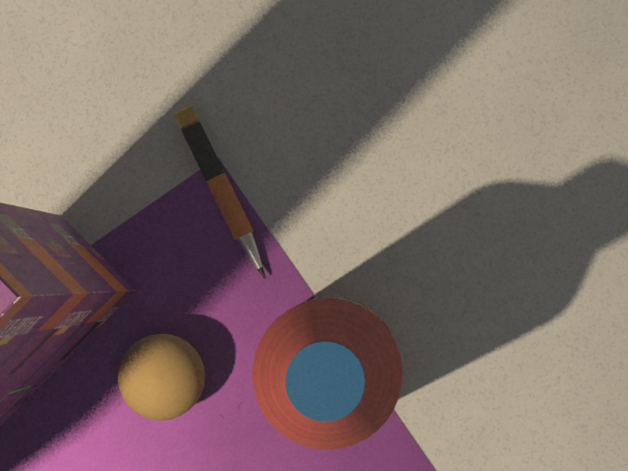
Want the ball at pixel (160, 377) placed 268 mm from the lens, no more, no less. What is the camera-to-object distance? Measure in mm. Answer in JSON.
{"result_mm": 826}
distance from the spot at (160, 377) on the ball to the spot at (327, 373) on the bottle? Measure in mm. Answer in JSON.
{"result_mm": 156}
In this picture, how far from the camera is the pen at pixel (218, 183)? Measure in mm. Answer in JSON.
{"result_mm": 857}
